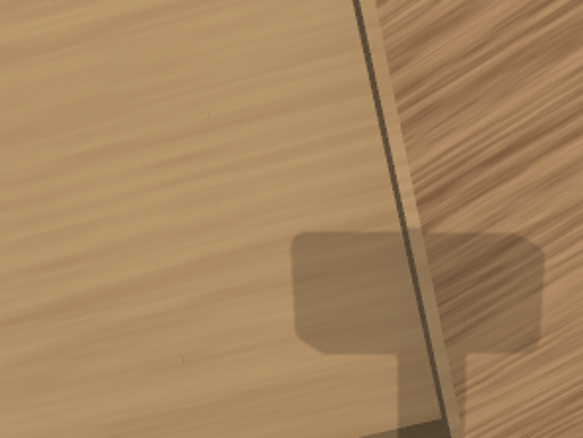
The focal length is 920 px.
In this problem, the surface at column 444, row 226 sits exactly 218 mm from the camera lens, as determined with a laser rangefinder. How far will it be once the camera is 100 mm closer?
It works out to 118 mm.
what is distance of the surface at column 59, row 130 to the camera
195 mm from the camera.
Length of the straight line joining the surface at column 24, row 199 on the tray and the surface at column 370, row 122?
It comes to 78 mm.
